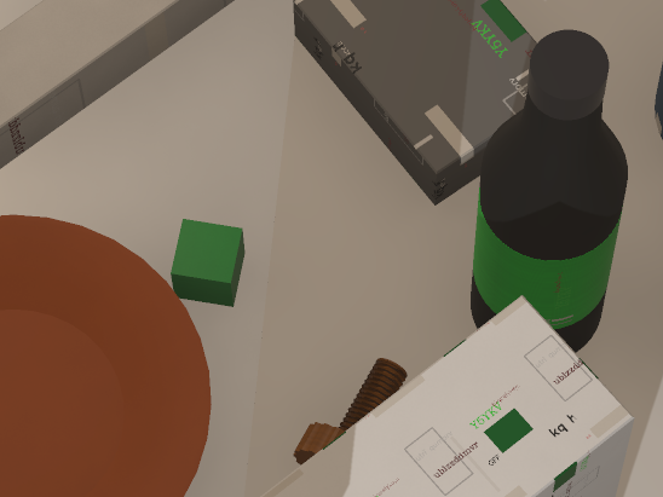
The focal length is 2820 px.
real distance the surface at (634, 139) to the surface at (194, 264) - 0.22 m
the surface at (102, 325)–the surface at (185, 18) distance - 0.16 m
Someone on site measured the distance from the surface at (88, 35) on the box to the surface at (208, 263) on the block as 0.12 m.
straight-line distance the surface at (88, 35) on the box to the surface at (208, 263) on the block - 0.12 m
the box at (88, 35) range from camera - 1.26 m
